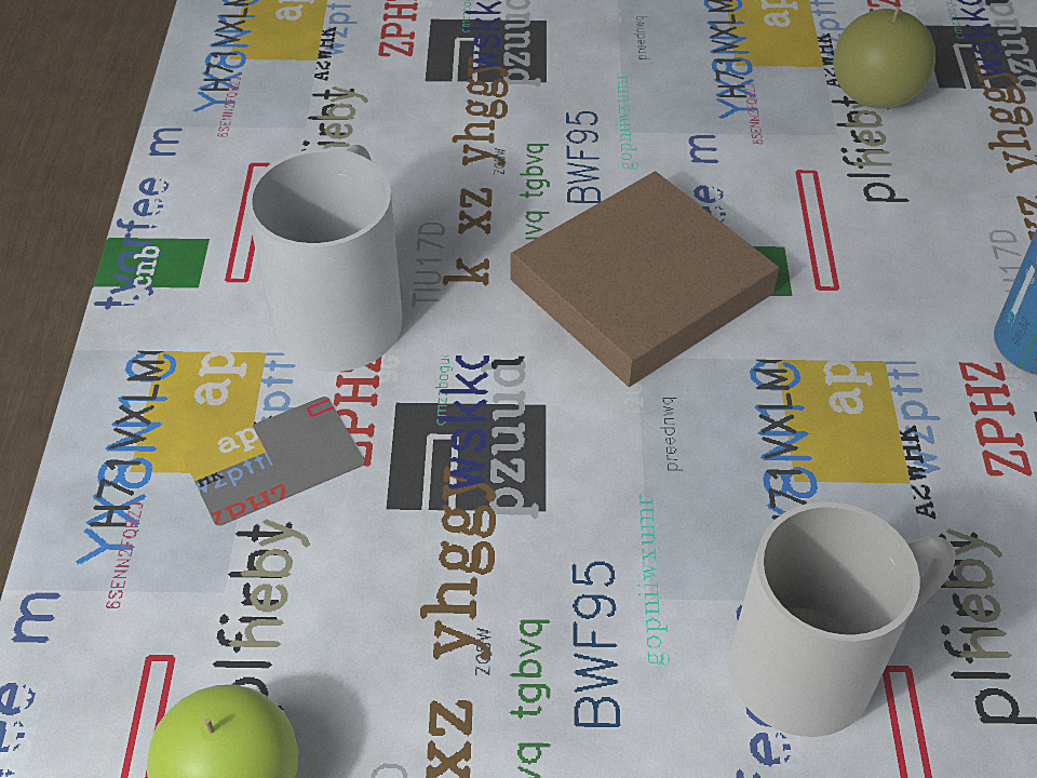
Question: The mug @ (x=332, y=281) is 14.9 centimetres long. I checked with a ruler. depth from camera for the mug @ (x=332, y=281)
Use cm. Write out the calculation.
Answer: Physical span ≈ 14.9 cm (given)
Endpoints: (309, 150), (352, 369)
Span in the image = √((352 - 309)² + (369 - 150)²) = 223 px
Focal length ≈ 1330 px
Depth = focal length · physical span / span in the image = 1330 · 14.9 / 223 = 88.9 cm
